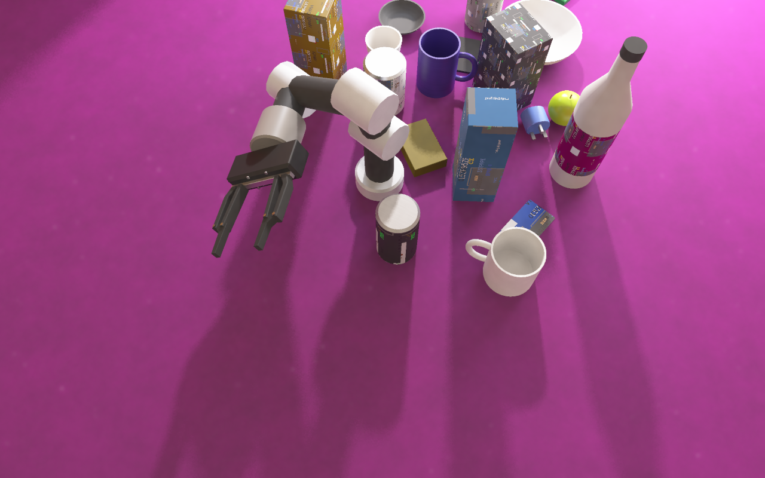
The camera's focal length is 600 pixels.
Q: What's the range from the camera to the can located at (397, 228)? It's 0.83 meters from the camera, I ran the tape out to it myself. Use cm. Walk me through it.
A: Distance = 83.0 cm (as stated)
Answer: 83.0 cm
